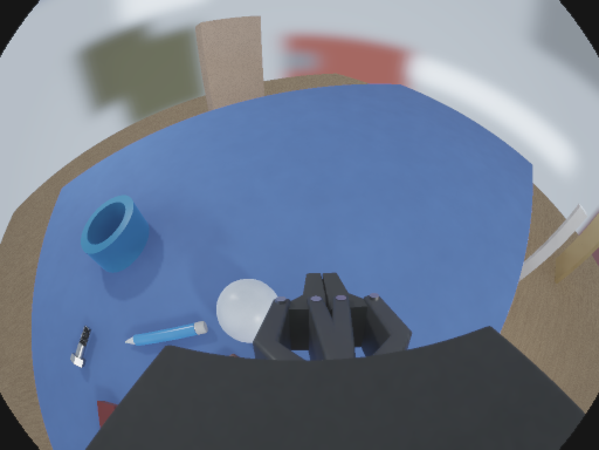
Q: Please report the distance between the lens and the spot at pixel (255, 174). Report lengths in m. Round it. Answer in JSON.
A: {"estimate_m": 0.34}
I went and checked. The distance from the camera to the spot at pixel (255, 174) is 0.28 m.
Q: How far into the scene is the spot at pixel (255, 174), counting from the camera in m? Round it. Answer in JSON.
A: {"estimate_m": 0.28}
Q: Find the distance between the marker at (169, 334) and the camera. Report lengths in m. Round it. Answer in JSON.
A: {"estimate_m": 0.14}
